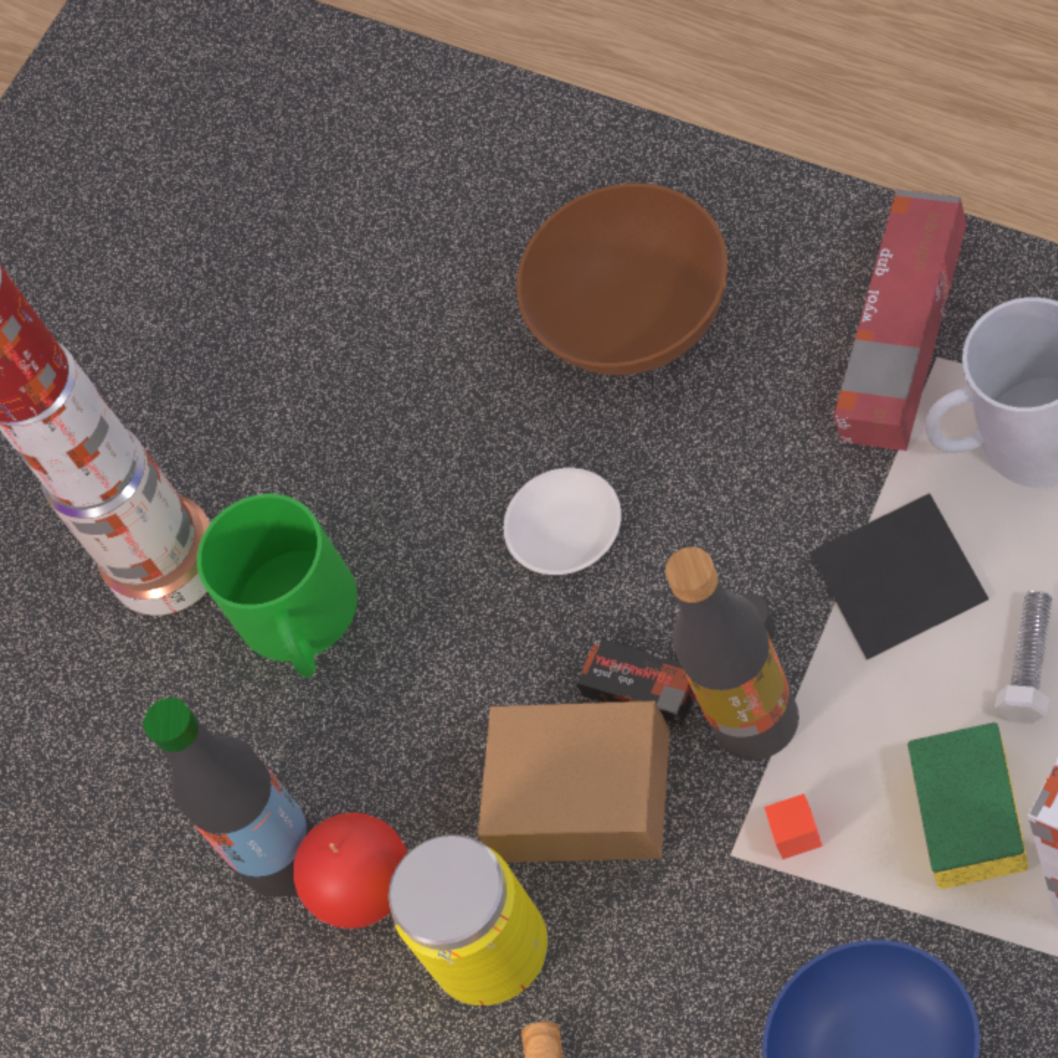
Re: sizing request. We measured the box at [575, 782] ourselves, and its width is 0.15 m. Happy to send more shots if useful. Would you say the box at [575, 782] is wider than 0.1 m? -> Yep.
